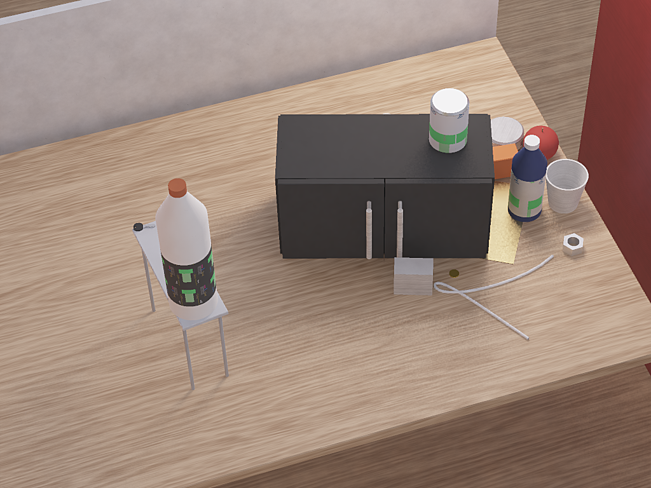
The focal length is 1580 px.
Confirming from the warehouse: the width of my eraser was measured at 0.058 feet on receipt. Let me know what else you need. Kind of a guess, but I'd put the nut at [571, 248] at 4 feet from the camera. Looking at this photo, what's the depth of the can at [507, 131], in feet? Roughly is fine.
roughly 11 feet
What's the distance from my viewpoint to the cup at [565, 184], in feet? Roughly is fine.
roughly 11 feet
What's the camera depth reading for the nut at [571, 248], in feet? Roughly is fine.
roughly 10 feet
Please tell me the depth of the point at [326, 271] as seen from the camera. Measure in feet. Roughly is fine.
roughly 10 feet
